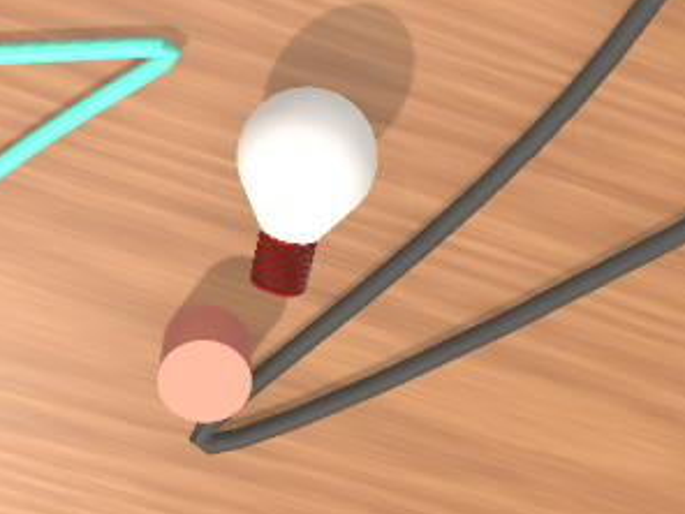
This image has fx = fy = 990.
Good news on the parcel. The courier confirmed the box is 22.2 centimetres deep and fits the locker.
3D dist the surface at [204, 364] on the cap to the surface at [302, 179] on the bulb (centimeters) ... 5.7
